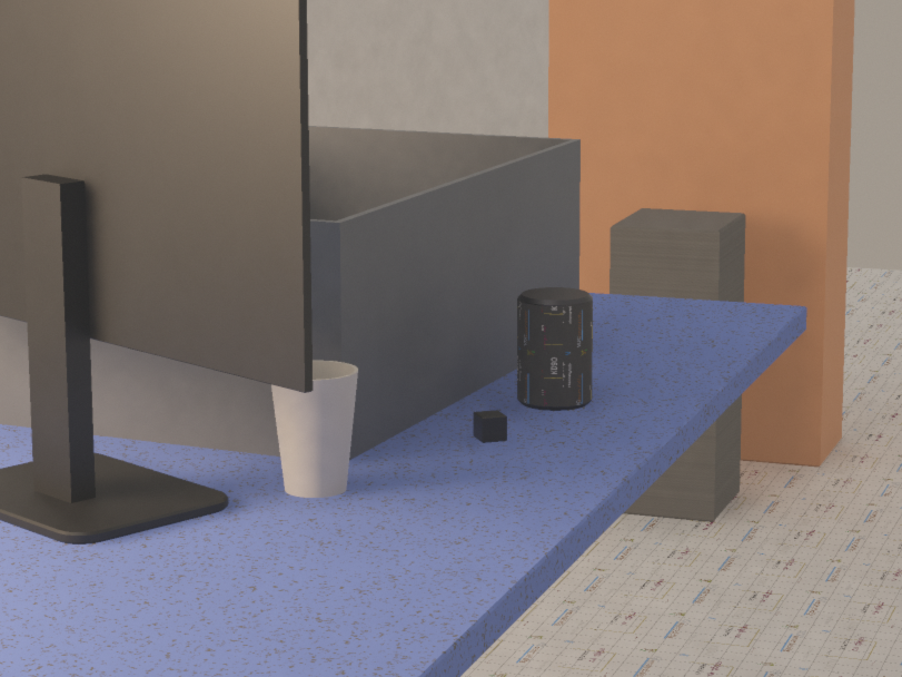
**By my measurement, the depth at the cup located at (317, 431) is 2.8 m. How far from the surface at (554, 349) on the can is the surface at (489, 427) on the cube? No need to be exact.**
0.2 m

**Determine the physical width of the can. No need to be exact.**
0.1 m

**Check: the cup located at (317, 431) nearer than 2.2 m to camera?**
Nope.

